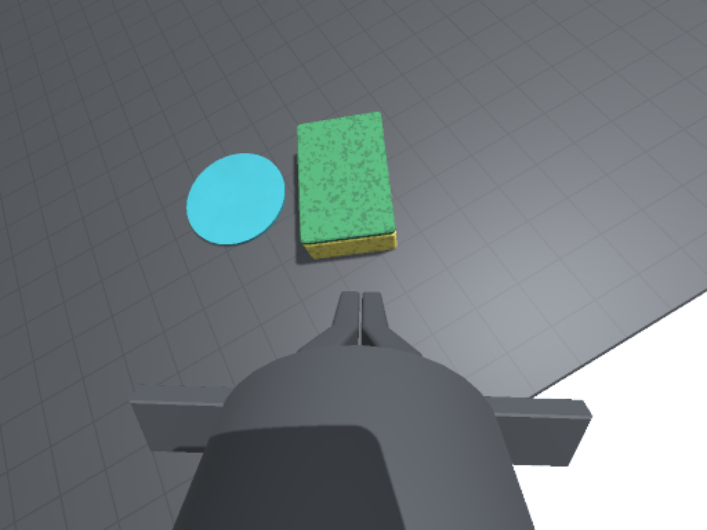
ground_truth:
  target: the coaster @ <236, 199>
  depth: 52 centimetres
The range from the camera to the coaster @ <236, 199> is 52 centimetres.
